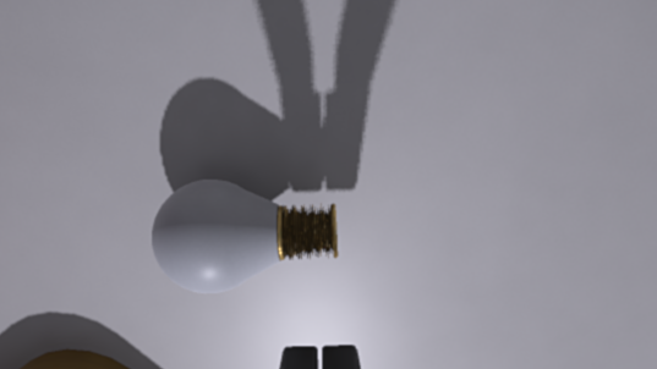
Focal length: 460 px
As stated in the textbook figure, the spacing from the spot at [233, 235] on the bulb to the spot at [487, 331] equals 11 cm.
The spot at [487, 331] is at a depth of 18 cm.
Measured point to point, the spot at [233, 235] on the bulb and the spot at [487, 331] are 11 cm apart.
